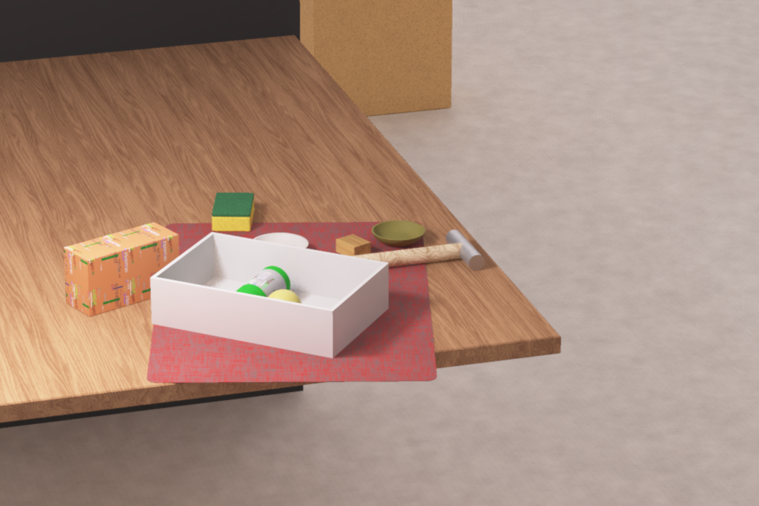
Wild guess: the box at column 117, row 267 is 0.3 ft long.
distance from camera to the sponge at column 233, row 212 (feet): 15.2
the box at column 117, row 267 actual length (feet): 0.6
